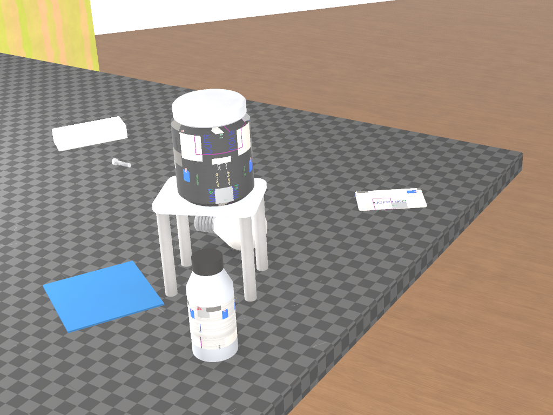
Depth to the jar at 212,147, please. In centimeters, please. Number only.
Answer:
97.3
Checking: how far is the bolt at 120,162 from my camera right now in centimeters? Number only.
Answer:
137.5
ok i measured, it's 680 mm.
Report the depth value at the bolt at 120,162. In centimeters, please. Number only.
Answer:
68
